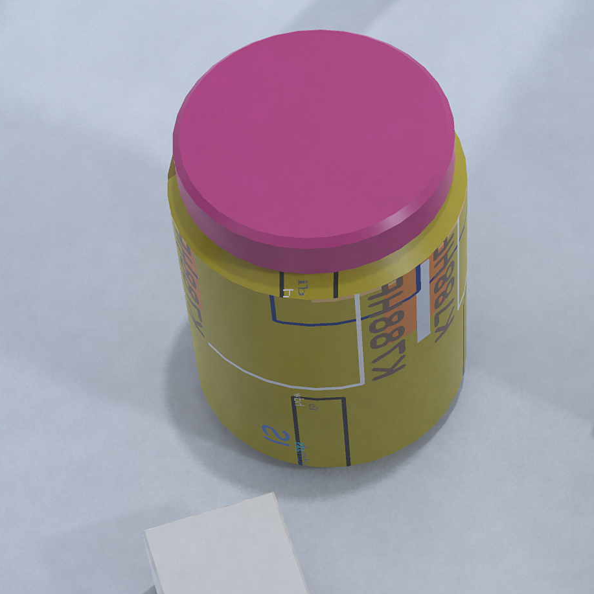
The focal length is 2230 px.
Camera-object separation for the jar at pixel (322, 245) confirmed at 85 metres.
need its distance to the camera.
About 0.57 metres, going by the photo. Is 85 metres a typo?
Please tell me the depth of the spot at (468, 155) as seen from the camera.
It's about 0.73 metres away.
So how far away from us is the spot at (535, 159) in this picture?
Roughly 0.72 metres.
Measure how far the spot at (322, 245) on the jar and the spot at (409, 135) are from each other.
Roughly 0.04 metres.
